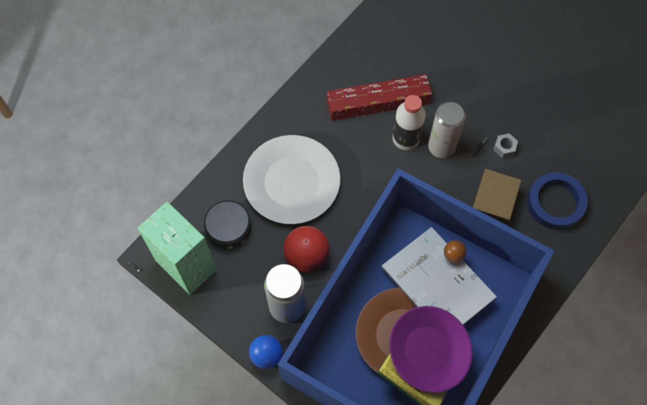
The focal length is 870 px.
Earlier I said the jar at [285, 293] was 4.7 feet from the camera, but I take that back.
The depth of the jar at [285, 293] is 4.6 feet.
